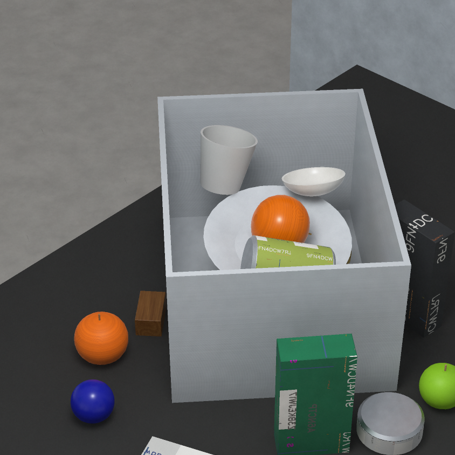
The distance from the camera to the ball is 1.61 meters.
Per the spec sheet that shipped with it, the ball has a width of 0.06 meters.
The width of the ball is 0.06 meters.
